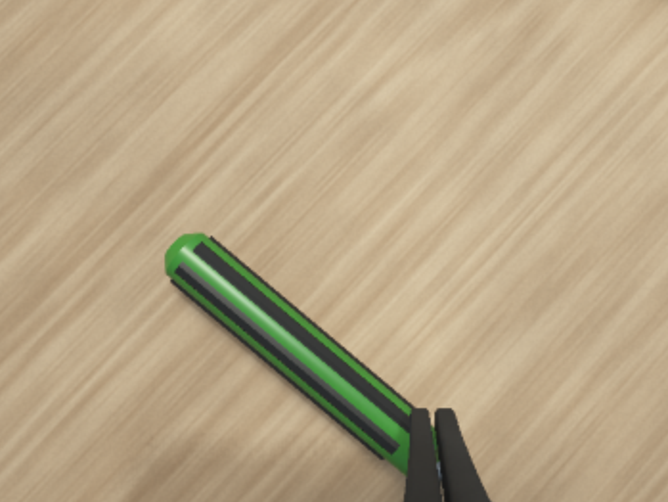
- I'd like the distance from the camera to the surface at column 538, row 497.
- 16.3 cm
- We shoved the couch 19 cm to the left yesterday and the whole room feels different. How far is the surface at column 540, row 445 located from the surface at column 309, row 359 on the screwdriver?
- 6.2 cm
